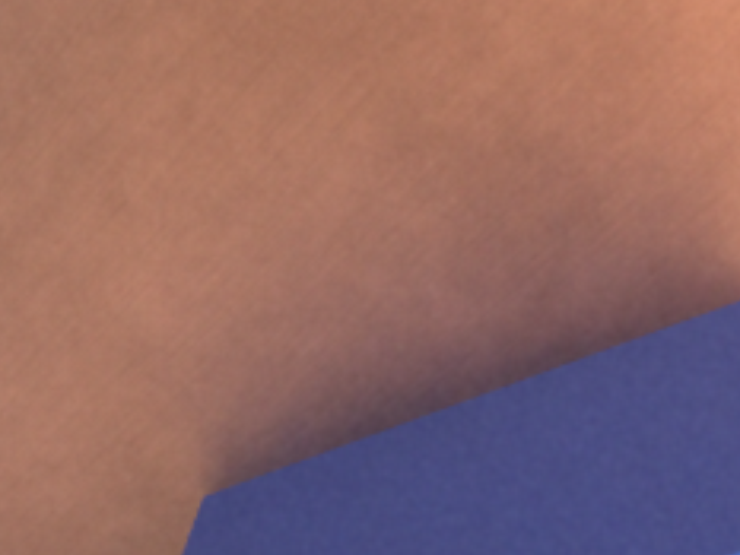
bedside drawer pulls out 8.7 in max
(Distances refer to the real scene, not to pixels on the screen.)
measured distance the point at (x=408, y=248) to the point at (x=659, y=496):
2.7 in
